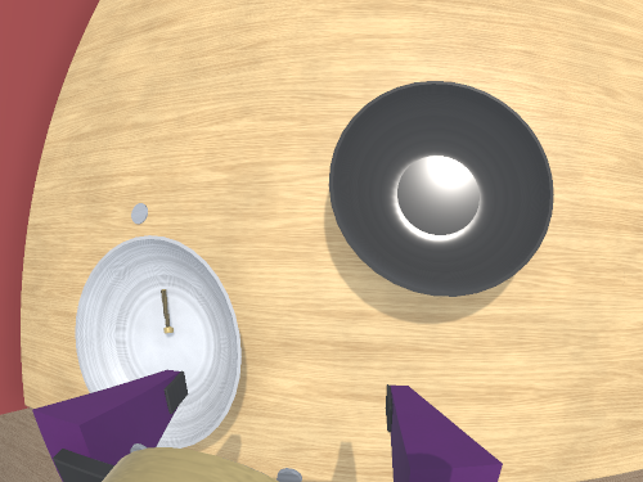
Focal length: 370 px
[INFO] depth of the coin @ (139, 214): 34.6 centimeters
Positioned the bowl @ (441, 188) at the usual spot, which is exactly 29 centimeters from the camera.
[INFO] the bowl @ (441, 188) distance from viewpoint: 29 centimeters
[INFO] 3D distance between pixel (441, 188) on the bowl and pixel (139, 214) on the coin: 28.5 centimeters
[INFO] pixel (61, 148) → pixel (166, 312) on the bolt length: 28.1 centimeters
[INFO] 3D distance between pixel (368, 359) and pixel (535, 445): 16.7 centimeters
